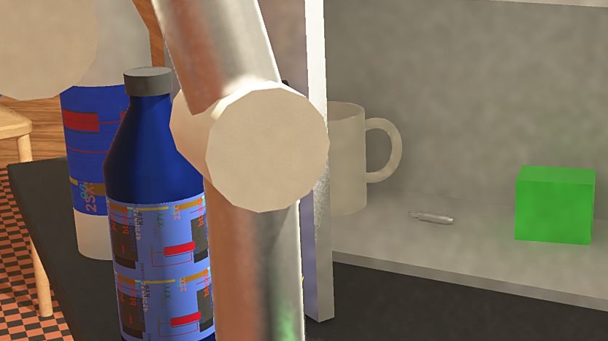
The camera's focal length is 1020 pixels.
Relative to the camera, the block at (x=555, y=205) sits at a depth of 0.861 meters.
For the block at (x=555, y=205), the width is 0.065 meters.
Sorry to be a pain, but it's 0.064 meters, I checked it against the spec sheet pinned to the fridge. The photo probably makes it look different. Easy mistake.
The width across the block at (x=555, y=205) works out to 0.064 meters.
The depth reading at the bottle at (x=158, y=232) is 0.643 meters.
